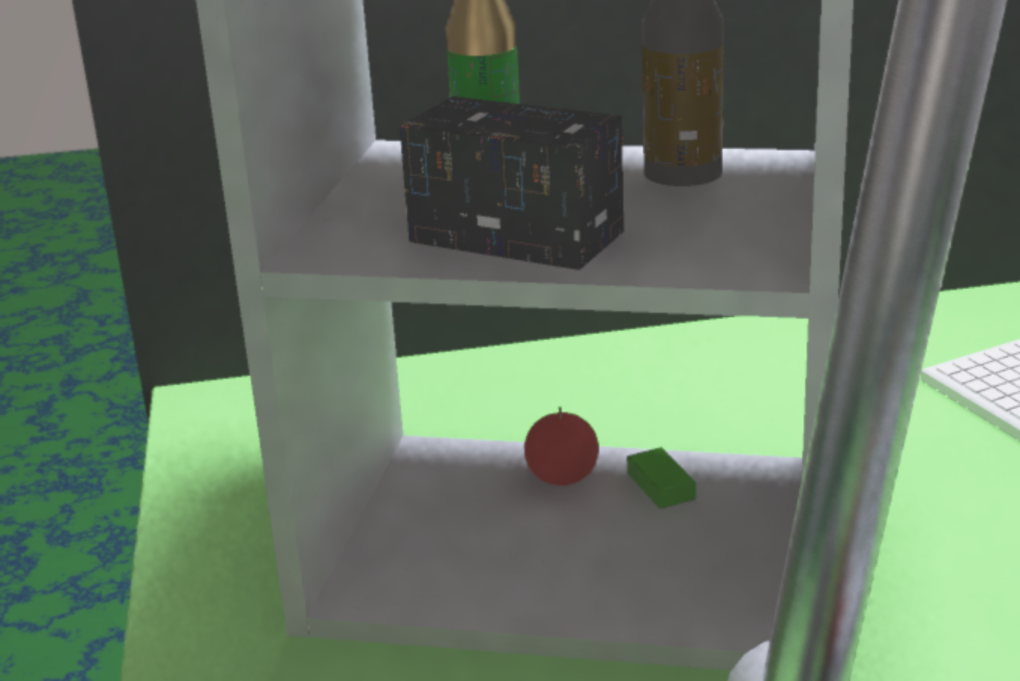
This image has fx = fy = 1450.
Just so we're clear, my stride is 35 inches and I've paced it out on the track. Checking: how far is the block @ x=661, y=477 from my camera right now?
45.2 inches.

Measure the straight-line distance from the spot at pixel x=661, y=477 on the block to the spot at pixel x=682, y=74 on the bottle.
13 inches.

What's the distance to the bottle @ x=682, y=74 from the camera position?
39.1 inches.

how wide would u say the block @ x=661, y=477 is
1.4 inches.

